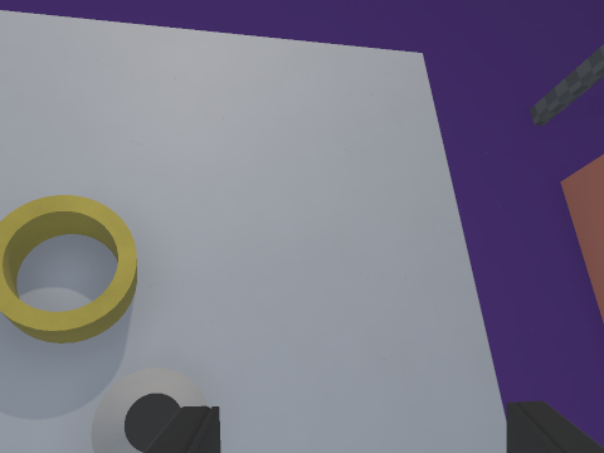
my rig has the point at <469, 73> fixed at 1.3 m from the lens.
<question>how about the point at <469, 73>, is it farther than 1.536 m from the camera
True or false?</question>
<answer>False</answer>
